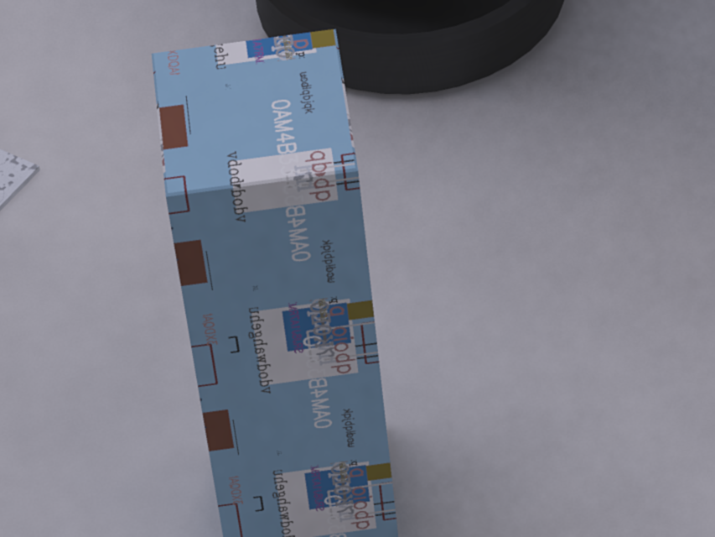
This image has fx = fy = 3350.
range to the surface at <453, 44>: 142.6 cm
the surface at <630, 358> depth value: 133.2 cm
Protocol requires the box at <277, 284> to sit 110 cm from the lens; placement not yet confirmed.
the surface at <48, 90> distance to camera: 146.9 cm
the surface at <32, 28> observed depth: 149.8 cm
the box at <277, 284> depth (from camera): 115.2 cm
